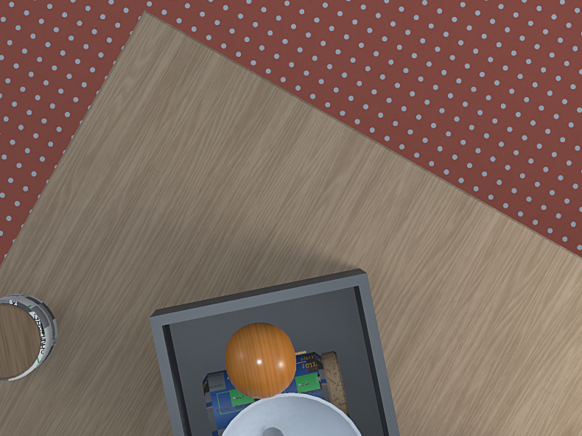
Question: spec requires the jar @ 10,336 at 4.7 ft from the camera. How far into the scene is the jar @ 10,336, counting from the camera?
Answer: Around 5.7 ft.

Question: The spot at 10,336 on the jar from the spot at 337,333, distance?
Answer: They're about 1.1 ft apart.

